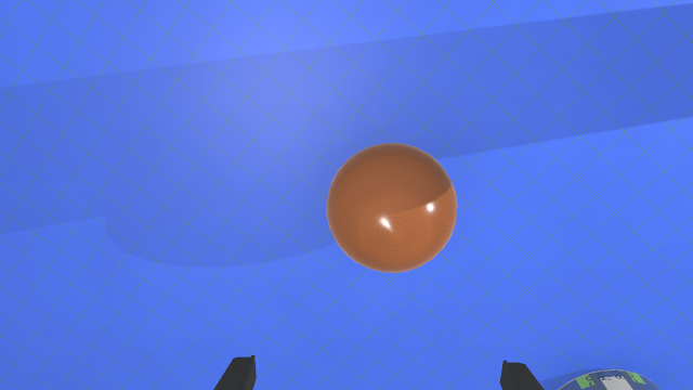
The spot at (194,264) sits 11.5 in from the camera.
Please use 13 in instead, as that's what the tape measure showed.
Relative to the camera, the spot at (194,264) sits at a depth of 13 in.
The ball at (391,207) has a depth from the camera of 9.1 in.
